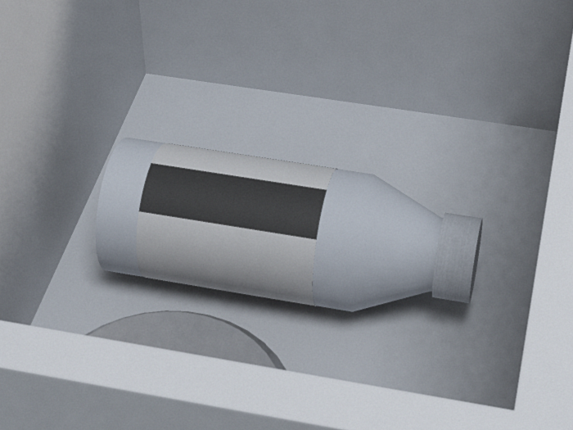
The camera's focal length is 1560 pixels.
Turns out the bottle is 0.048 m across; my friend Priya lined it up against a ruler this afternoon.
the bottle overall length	0.132 m.
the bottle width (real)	0.048 m.
